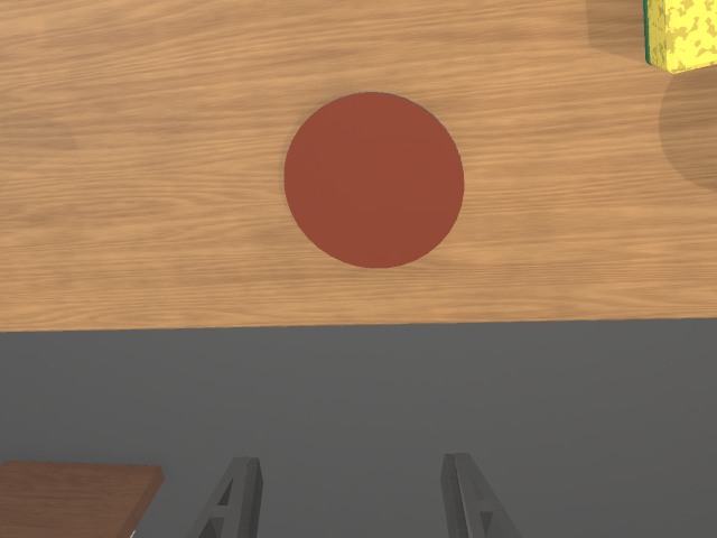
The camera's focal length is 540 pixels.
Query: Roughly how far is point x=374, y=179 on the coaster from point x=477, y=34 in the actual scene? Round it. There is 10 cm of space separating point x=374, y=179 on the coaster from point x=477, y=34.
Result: 10 cm
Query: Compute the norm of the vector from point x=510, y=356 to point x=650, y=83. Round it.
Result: 120 cm
